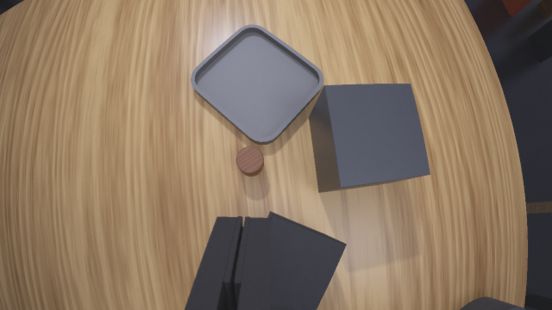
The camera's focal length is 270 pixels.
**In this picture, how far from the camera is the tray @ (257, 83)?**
0.222m

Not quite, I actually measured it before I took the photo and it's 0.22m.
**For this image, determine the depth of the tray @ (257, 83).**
0.22m

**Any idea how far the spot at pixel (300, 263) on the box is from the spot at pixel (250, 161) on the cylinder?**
0.082m

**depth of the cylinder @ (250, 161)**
0.189m

